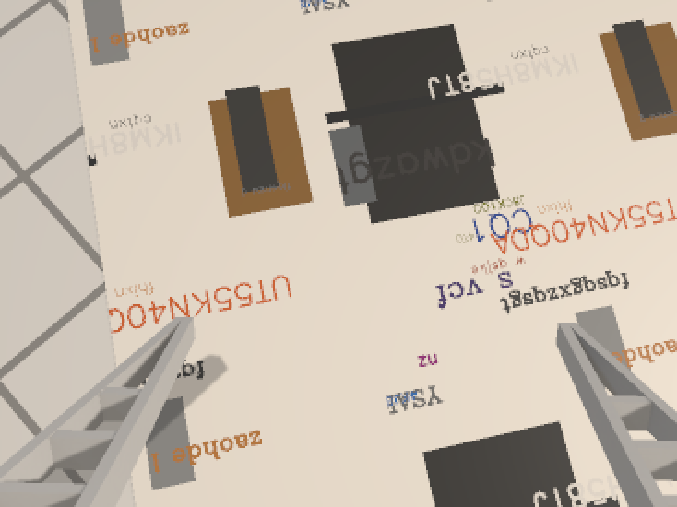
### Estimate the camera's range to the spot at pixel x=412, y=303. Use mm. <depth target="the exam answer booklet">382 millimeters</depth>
227 millimeters

